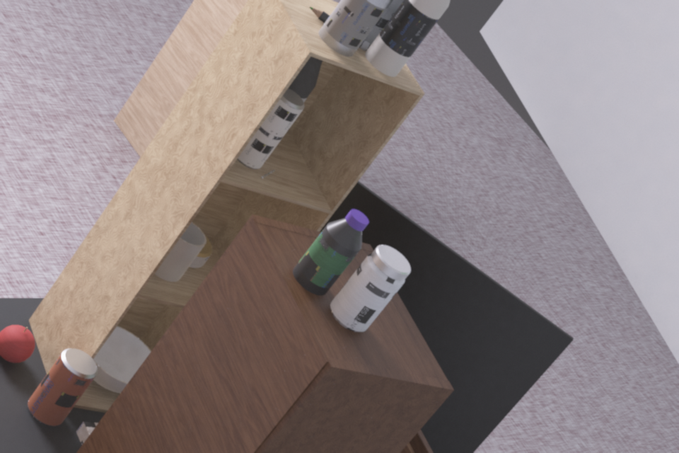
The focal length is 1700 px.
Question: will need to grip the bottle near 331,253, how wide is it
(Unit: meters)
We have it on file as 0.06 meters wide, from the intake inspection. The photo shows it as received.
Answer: 0.06 meters

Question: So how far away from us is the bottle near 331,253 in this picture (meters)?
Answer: 2.48 meters

